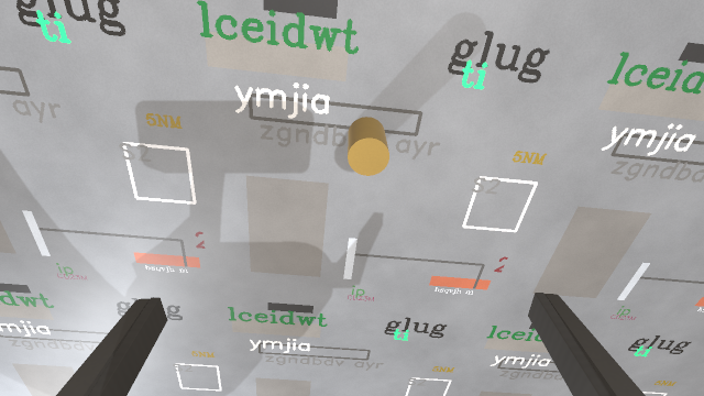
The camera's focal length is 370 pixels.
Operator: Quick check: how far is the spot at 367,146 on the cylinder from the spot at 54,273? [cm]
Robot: 23.7 cm
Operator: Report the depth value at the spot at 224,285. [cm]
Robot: 26 cm
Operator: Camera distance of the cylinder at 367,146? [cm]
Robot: 17.3 cm
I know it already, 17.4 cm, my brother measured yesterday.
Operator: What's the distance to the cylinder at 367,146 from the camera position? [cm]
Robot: 17.4 cm
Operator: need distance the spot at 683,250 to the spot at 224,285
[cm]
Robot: 31 cm
